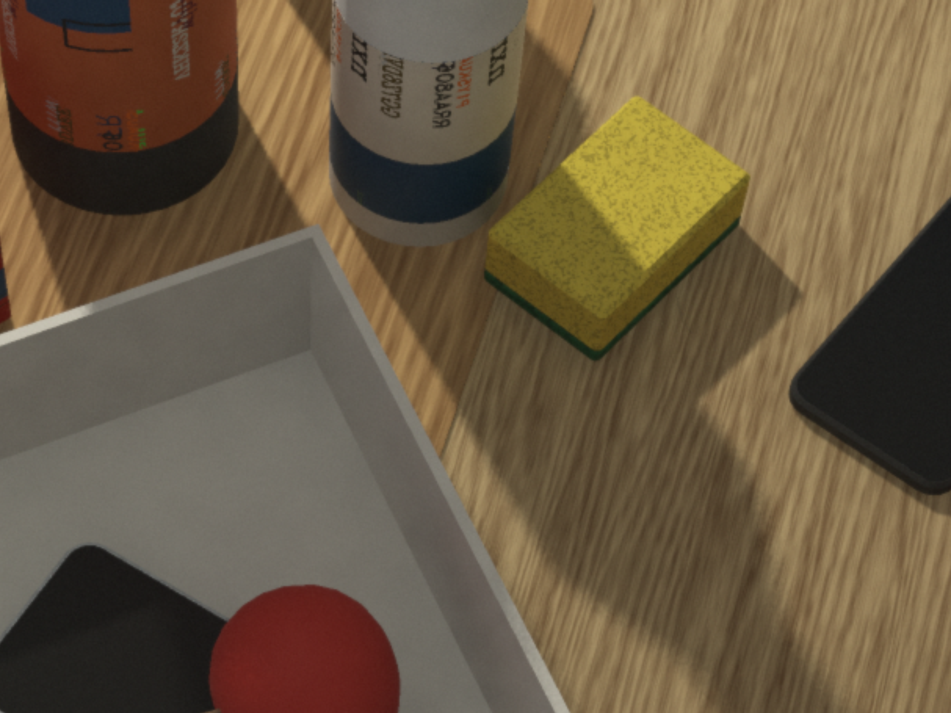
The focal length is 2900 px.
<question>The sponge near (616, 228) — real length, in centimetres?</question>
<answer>It comes to about 9 centimetres.</answer>
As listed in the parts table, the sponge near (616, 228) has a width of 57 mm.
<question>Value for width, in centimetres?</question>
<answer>I'll go with the given 5.7 centimetres.</answer>
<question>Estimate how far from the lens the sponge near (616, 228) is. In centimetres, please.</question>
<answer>97.5 centimetres from the camera.</answer>
